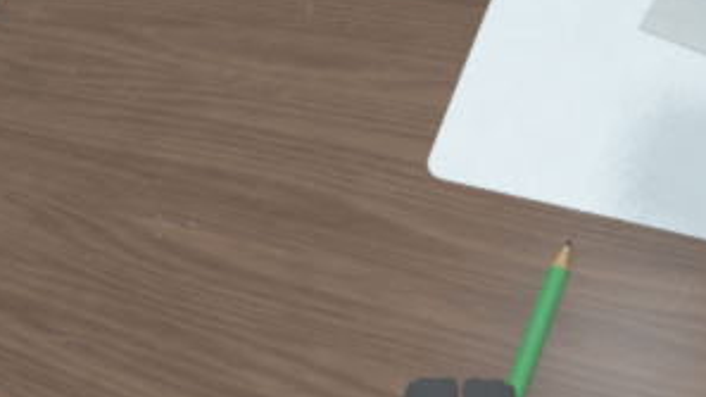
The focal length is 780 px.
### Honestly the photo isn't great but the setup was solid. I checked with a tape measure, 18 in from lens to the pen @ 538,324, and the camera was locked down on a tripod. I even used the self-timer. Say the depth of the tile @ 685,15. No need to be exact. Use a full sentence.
The depth of the tile @ 685,15 is 21 in.

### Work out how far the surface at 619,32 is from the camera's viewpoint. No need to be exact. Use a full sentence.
The range from the camera to the surface at 619,32 is 22 in.

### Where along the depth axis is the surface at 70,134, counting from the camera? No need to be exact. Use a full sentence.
The camera sees the surface at 70,134 at a depth of 26 in.

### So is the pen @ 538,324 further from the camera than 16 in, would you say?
Yes.

